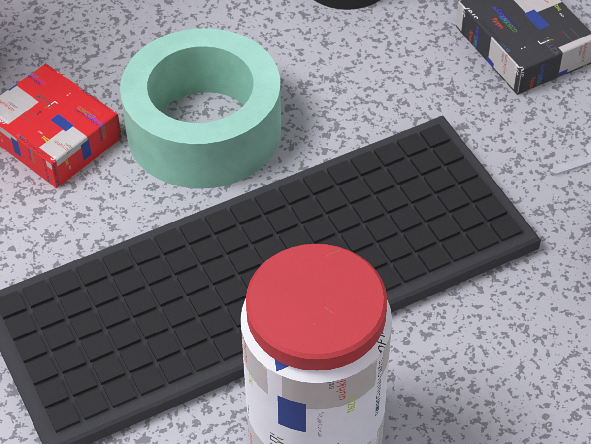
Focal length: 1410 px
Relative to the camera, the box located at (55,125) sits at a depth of 1.01 metres.
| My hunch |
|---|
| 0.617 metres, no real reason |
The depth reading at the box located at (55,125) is 1.01 metres.
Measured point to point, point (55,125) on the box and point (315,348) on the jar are 0.351 metres apart.
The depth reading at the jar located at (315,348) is 0.743 metres.
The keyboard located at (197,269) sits 0.942 metres from the camera.
